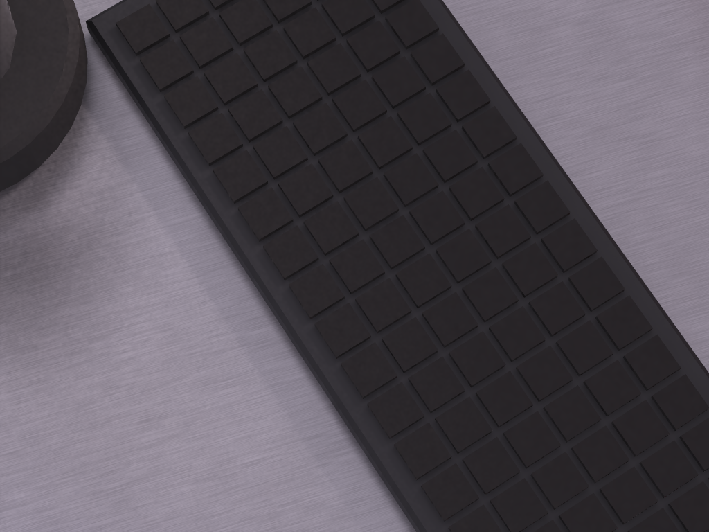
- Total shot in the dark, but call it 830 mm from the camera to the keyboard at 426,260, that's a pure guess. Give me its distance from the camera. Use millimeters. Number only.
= 765
